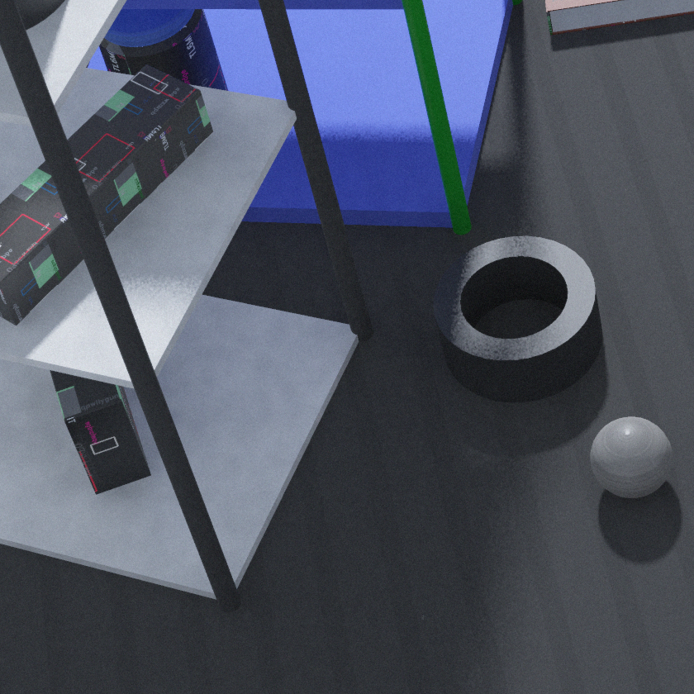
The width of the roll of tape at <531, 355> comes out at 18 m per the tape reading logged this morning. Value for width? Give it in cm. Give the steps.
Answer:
18 m can't be right, so I'll go by the picture.
Distance: about 181.8 cm
Endpoints: (439, 332), (598, 306)
Size in the image = sqrt((598 - 439)^2 + (332 - 306)^2) = 161 px
Focal length: about 2600 px
Actual size = distance * size in the image / focal length = 181.8 * 161 / 2600 = 11.3 cm
